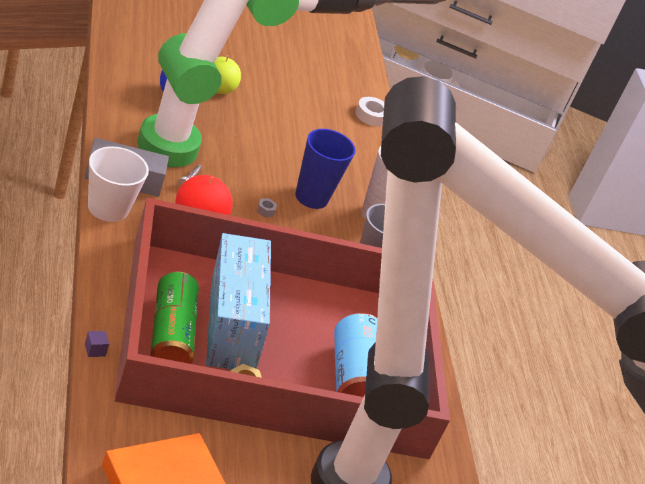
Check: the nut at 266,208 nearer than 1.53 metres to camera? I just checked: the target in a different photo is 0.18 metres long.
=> No
